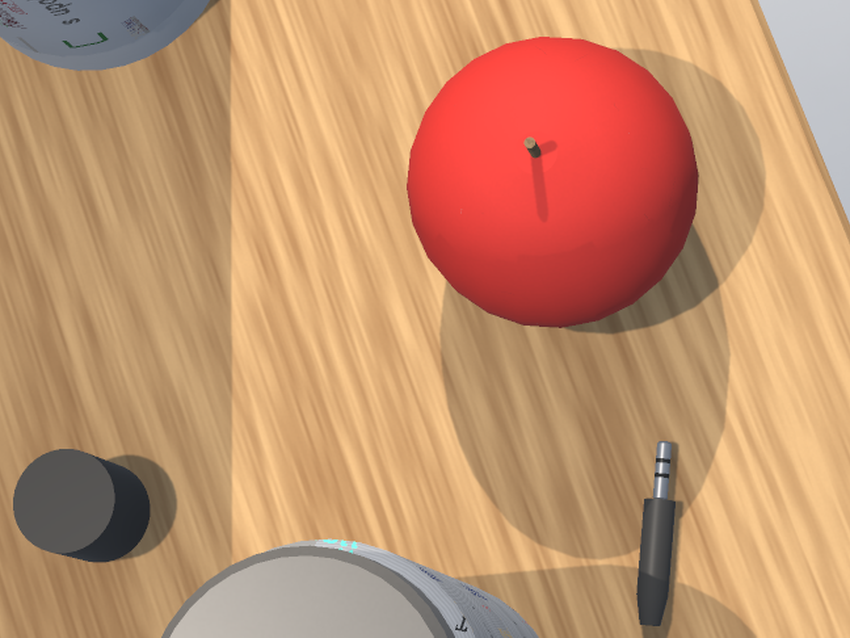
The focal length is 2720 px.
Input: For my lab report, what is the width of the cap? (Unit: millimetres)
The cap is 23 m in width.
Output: 23 m can't be right. It looks like about 23 mm.
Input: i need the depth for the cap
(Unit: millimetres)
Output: 632 mm
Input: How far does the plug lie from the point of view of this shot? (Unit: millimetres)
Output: 642 mm
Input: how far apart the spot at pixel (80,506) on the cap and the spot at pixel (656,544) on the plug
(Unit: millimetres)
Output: 135 mm
